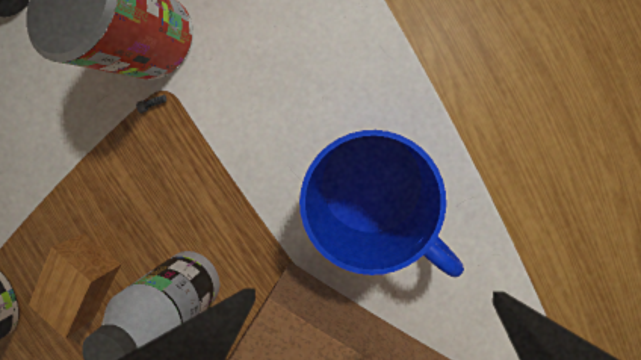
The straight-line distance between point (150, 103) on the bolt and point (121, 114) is 32 mm.
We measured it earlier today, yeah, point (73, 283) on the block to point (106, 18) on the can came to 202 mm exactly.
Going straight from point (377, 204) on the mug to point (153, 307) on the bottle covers 168 mm.
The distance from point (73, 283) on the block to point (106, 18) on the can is 202 mm.
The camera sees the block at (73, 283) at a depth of 315 mm.
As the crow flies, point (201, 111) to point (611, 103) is 952 mm.
